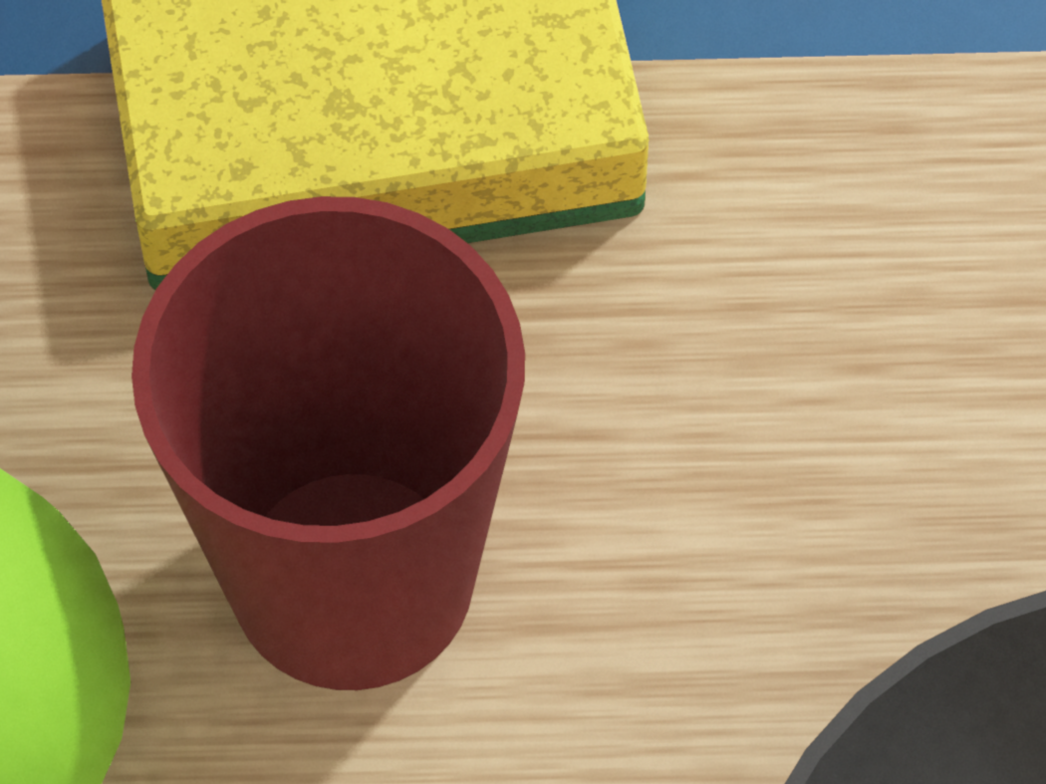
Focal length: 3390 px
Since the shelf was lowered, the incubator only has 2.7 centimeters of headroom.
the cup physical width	6 centimeters
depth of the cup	64 centimeters
